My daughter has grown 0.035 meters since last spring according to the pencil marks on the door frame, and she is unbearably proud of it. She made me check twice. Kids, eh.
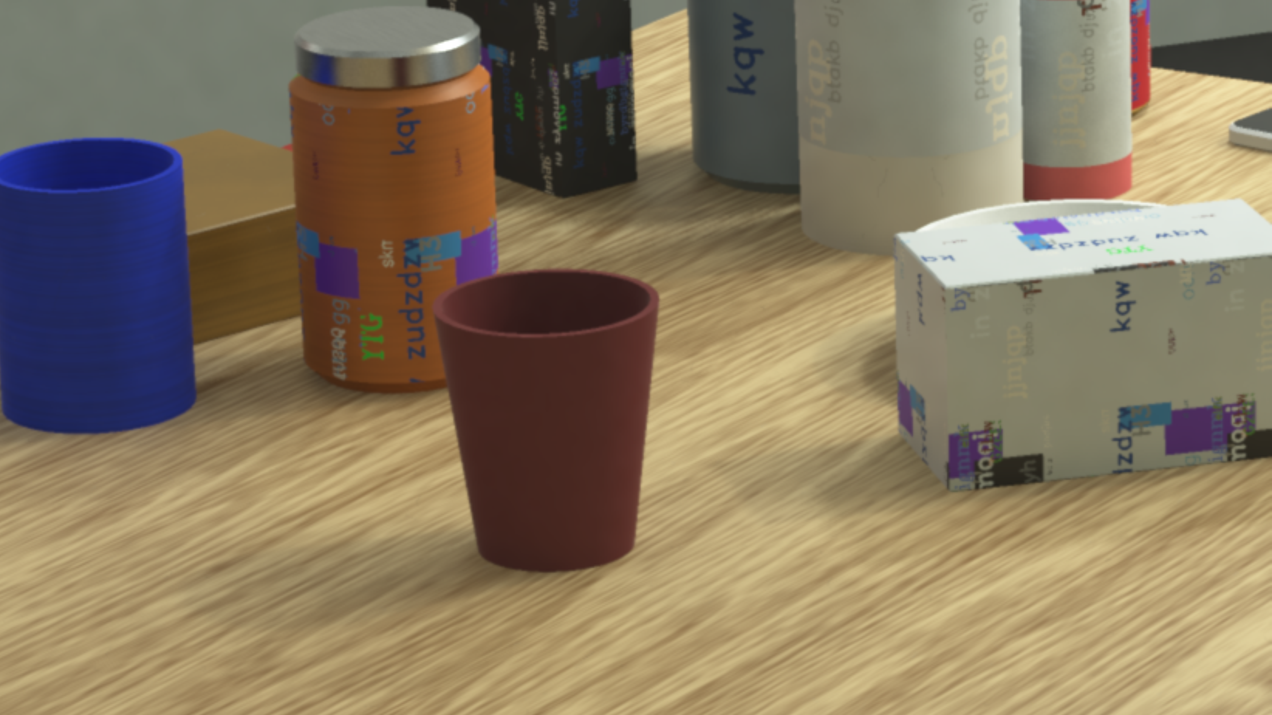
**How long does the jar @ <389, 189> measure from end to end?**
Estimated 0.14 meters.

